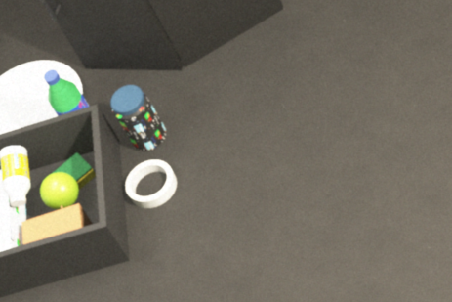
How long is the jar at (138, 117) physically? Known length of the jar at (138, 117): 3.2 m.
It looks closer to 0.14 m, so I'd double-check that 3.2 m.

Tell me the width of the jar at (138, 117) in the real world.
roughly 0.07 m

